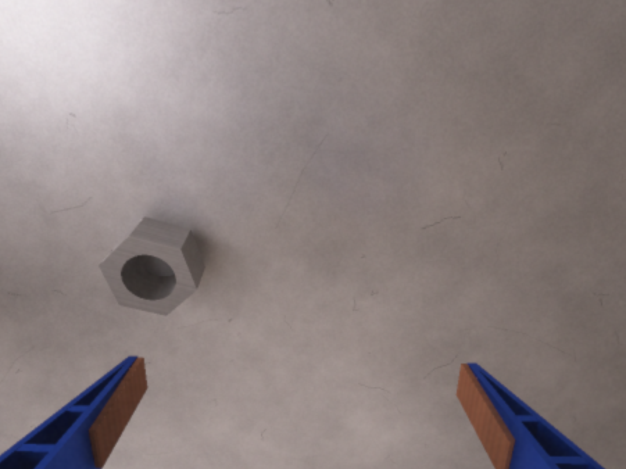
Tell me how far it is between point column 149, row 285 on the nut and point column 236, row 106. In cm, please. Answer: 8 centimeters.
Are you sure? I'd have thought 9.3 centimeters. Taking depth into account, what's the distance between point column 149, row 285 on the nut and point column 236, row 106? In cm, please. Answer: 8 centimeters.
